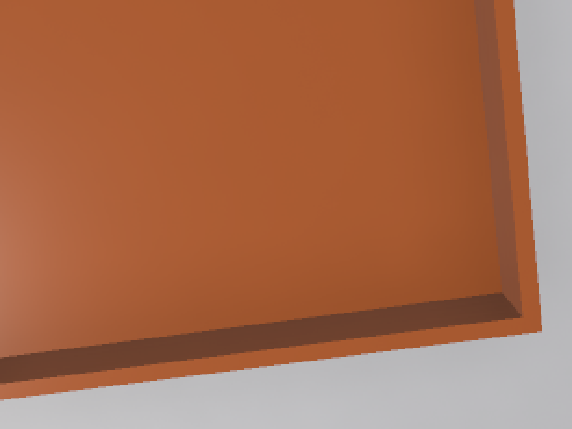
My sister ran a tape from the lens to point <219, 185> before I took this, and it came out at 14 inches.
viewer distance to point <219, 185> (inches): 14
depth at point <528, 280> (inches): 13
